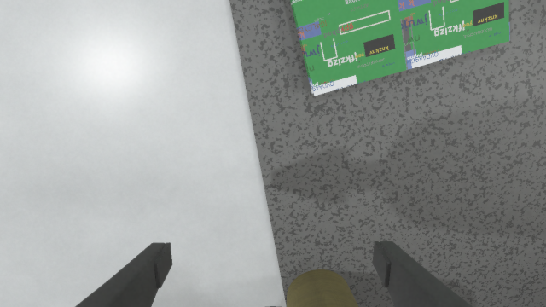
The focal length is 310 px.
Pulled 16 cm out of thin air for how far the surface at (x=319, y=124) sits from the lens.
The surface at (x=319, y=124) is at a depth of 21 cm.
